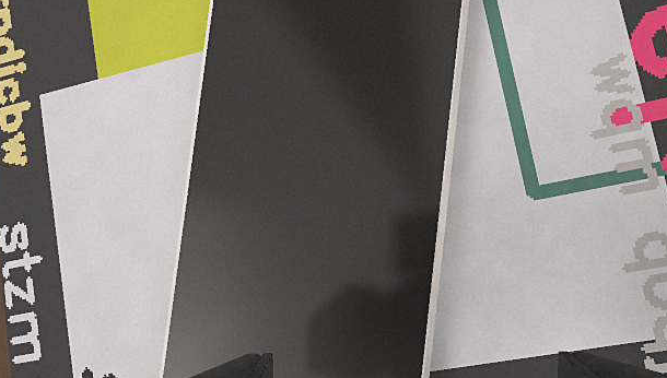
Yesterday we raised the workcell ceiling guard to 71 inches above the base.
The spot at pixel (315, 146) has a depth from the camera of 5.7 inches.
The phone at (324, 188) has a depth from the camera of 5.6 inches.
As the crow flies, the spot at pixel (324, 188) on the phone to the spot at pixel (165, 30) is 3.1 inches.
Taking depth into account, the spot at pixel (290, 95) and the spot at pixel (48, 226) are 3.7 inches apart.
